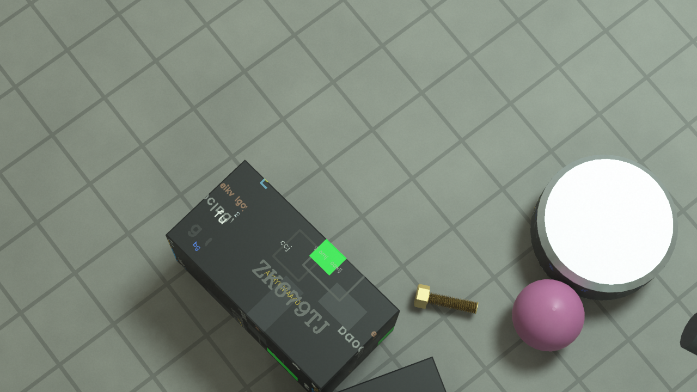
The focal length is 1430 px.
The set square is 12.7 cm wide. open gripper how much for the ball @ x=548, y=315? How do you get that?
Depth ≈ 84.3 cm
Edges: (512, 315), (584, 315)
Size in the image = 584 - 512 = 72 px
True size = depth × size in the image / focal length = 84.3 × 72 / 1430 = 4.2 cm
